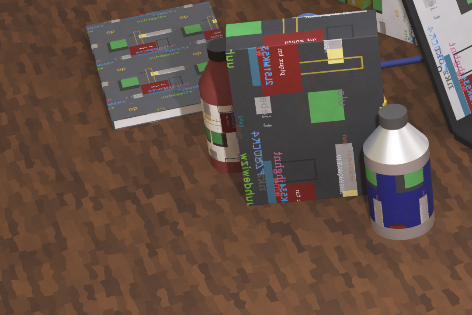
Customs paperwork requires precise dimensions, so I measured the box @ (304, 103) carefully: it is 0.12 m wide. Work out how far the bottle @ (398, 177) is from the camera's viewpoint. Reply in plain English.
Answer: Depth: 1.57 m.
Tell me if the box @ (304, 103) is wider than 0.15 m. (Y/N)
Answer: N
